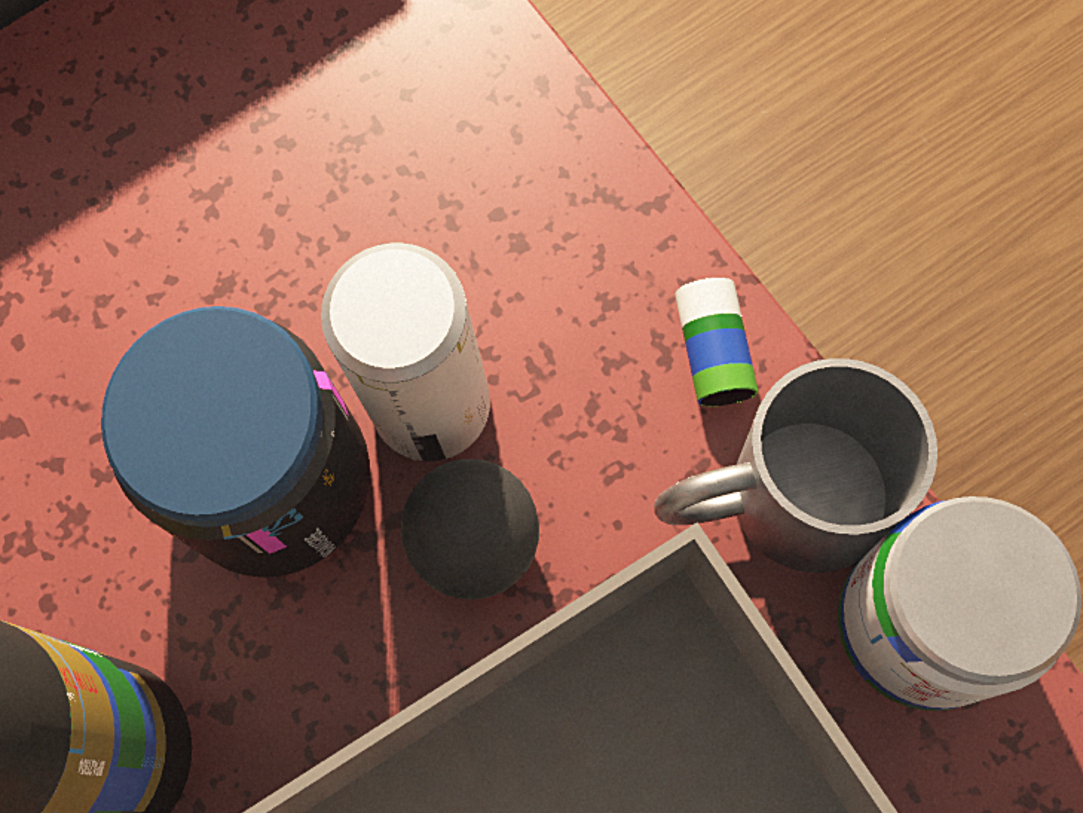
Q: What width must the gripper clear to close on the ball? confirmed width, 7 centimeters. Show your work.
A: True size ~ 7.0 cm (from the question)
So the width is 7.0 cm.
